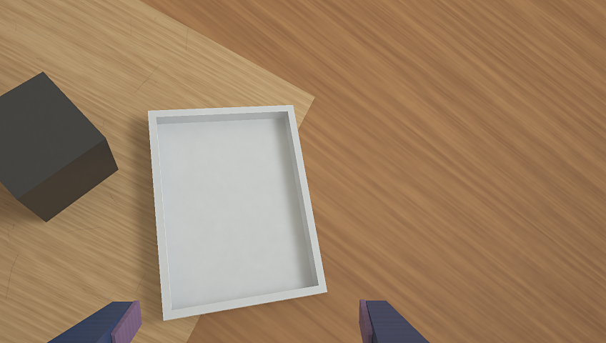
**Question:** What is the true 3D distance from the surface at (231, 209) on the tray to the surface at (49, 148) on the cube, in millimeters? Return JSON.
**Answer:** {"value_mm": 97}

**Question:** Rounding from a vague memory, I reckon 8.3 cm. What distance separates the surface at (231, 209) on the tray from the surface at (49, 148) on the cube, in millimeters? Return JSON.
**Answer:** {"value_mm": 97}

